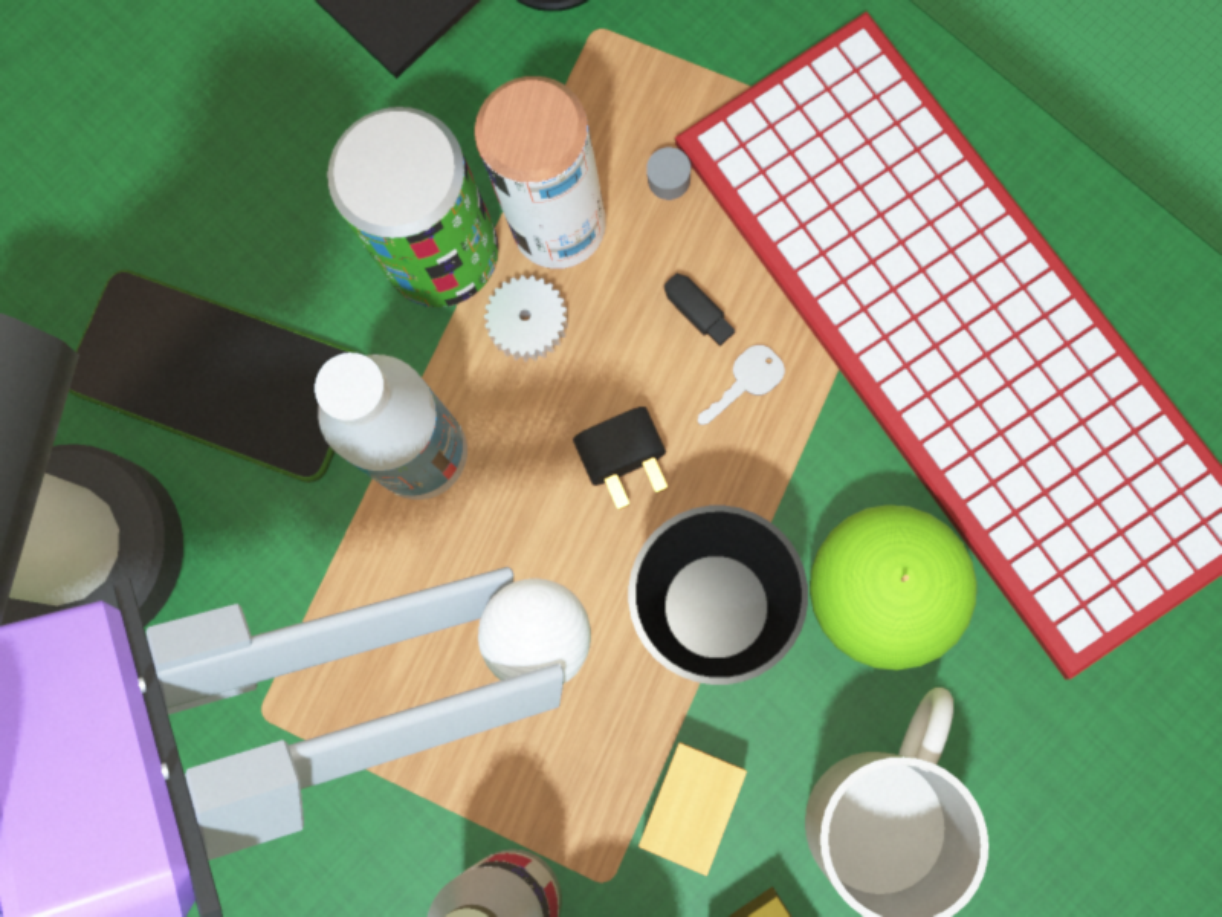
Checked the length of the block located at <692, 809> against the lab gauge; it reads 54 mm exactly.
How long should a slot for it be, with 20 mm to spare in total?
74 mm
